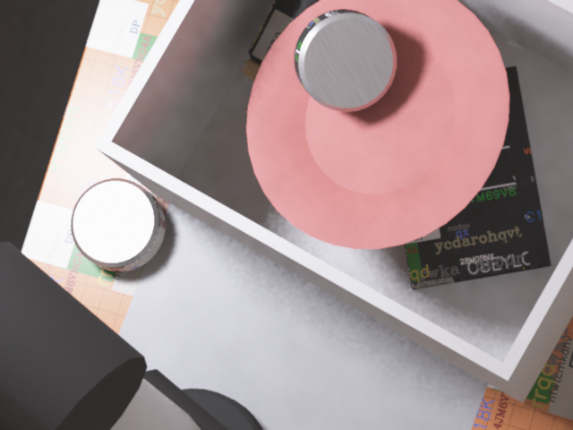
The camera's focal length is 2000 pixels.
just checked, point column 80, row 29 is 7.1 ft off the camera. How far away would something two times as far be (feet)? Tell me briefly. That would be 14.2 ft.
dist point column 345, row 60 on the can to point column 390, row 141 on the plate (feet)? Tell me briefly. Straight line: 0.2 ft.
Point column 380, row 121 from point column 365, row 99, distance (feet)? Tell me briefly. I get 0.1 ft.
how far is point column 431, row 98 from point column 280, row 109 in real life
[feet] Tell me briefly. 0.4 ft
